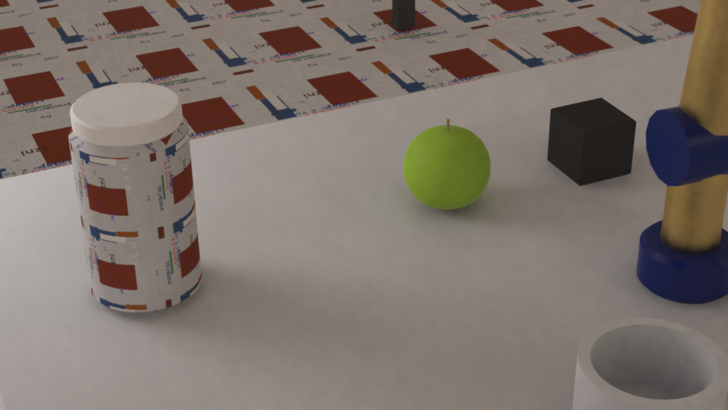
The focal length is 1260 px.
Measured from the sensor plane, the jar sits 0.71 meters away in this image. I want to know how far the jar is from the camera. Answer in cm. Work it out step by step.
Distance from the camera: about 71.0 cm, as given
There's nothing to calculate: the depth is 71.0 cm.
